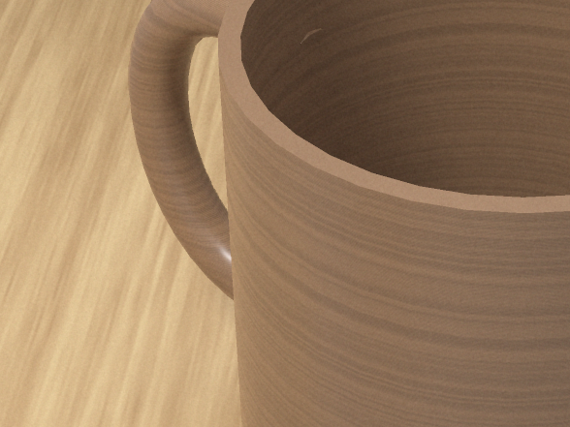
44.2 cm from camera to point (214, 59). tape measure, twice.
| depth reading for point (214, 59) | 44.2 cm |
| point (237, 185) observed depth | 25.7 cm |
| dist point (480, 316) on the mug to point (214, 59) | 21.7 cm |
